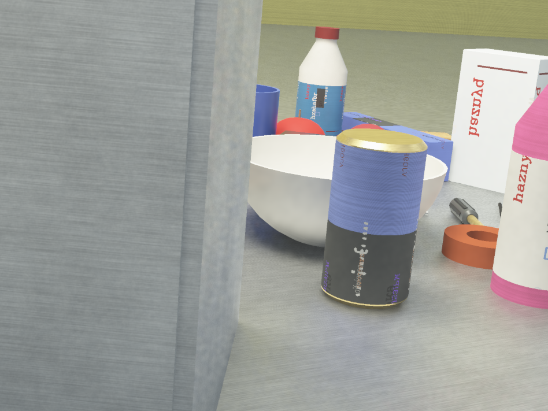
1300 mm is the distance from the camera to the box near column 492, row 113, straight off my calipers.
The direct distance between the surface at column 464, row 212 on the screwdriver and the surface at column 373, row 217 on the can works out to 366 mm.
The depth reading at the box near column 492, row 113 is 1300 mm.
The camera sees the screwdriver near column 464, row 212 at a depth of 1106 mm.
